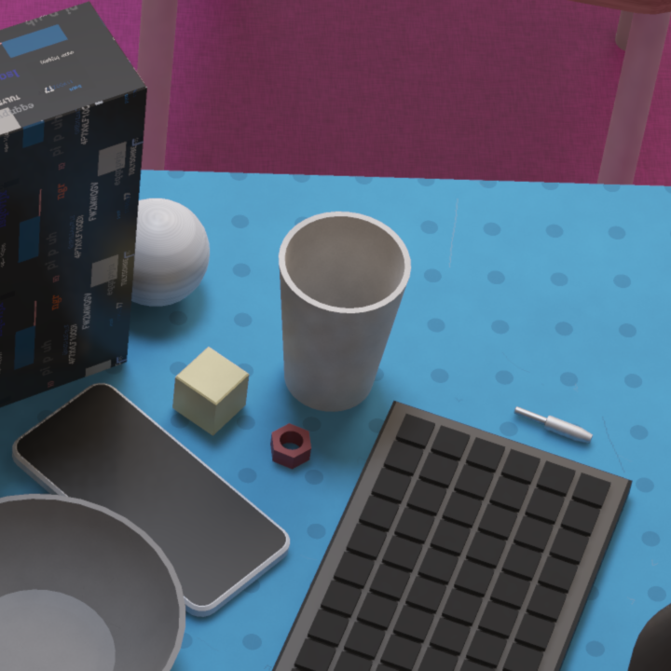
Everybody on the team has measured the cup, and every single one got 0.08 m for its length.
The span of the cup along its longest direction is 0.08 m.
